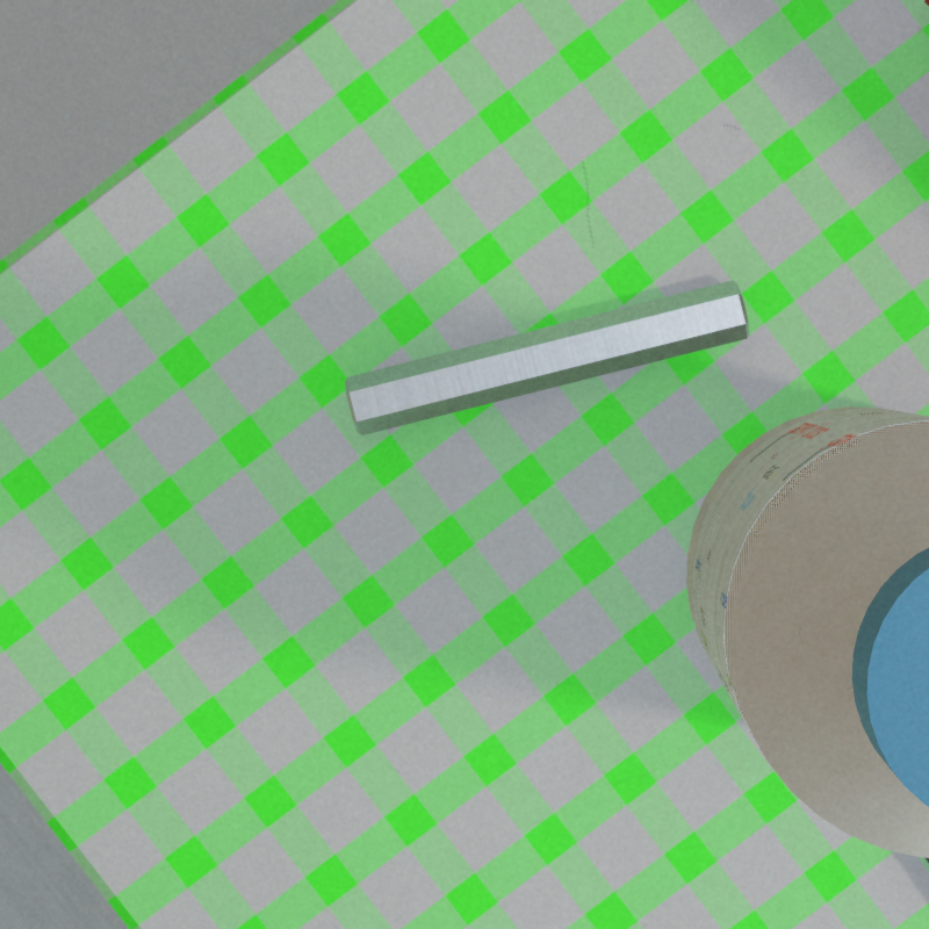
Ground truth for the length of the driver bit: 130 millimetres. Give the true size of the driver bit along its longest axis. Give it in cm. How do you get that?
Physical size ≈ 13.0 cm (from the question)
No estimate is needed, so the answer is 13.0 cm.
